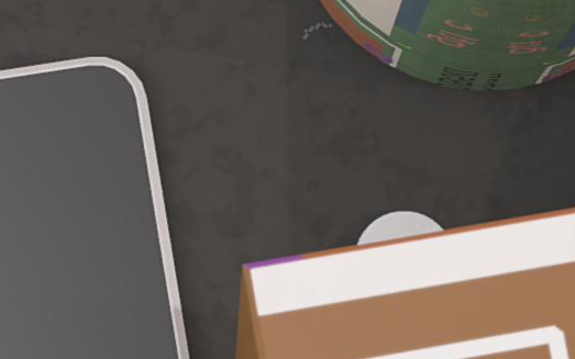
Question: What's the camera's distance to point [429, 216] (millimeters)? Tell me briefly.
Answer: I'd say 417 mm.

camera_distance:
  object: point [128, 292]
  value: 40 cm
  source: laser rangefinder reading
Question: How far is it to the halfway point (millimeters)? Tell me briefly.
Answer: It works out to 200 mm.

